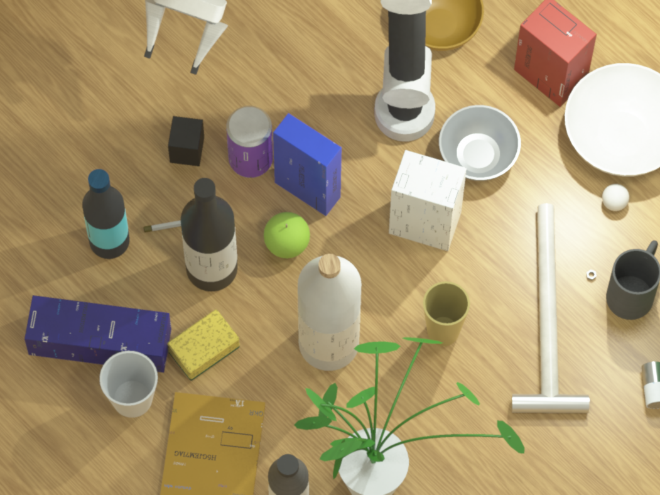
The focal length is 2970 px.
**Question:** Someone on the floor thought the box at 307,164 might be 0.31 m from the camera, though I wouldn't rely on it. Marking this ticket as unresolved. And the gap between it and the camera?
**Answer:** About 4.27 m

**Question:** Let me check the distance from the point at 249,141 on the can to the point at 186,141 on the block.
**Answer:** About 0.11 m

